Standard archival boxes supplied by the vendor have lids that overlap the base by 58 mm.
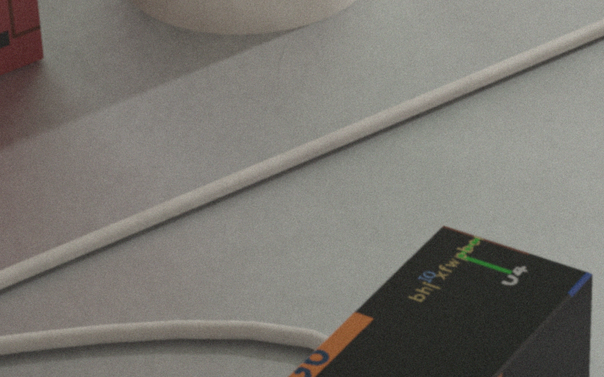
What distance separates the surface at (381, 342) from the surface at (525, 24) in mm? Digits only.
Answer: 237
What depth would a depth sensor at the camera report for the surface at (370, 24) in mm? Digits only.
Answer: 883
